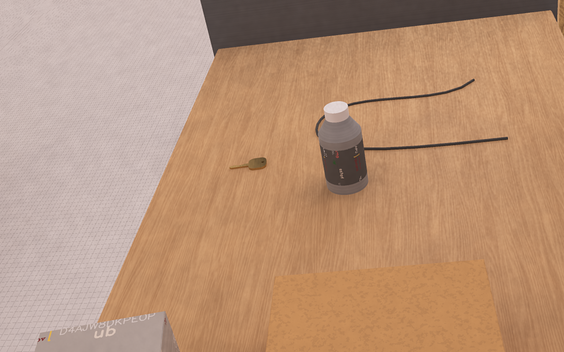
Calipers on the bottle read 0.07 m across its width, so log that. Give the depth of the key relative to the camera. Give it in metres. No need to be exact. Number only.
1.36

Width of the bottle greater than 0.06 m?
Yes.

